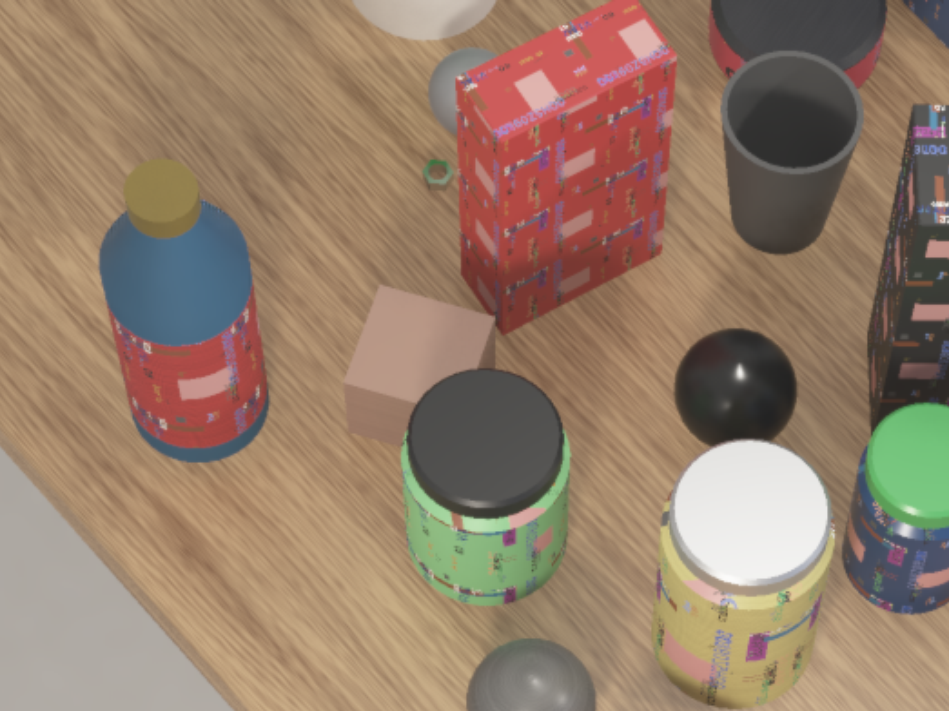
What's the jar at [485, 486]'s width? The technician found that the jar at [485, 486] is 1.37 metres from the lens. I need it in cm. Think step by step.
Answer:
Depth ~ 137.0 cm (your figure)
Opposite edges: (403, 486), (568, 486)
Size in pixels = 568 - 403 = 165 px
Focal length ~ 3400 px
Real size = depth * size in pixels / focal length = 137.0 * 165 / 3400 = 6.6 cm
